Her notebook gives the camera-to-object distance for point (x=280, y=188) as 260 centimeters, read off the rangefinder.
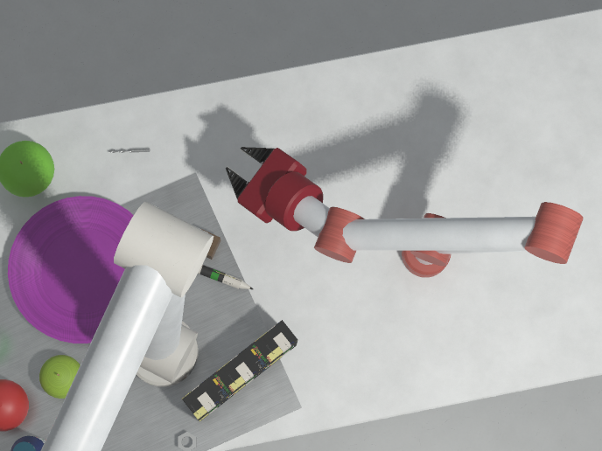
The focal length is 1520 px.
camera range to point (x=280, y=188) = 260 centimeters
